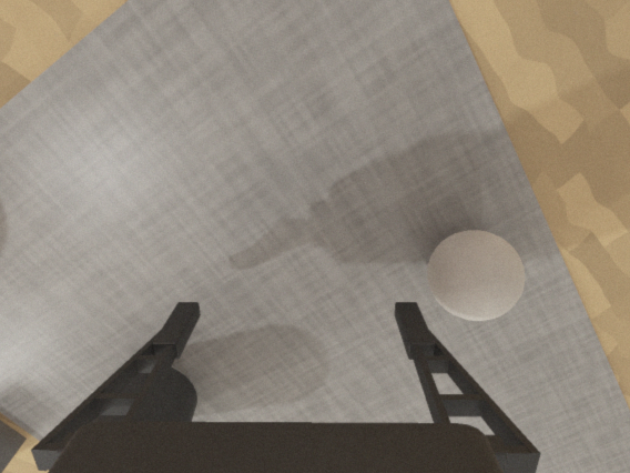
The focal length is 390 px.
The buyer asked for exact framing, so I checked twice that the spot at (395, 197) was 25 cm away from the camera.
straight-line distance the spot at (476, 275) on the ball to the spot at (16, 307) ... 30.9 cm
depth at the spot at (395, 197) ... 25 cm
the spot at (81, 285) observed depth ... 27.1 cm
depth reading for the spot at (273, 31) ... 20.9 cm
